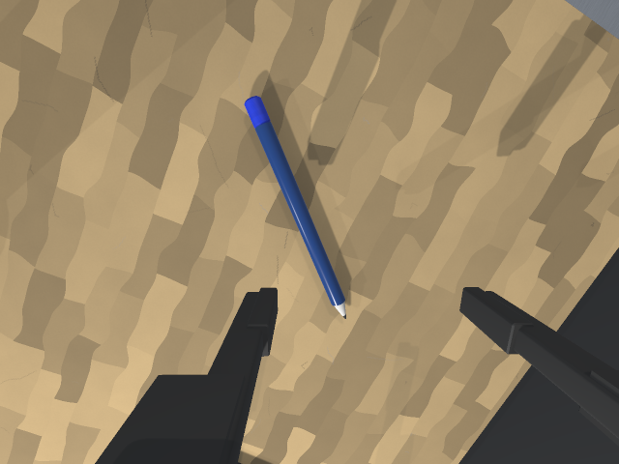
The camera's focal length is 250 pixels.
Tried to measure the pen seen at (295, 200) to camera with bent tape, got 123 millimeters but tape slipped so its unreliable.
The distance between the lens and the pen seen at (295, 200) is 139 millimeters.
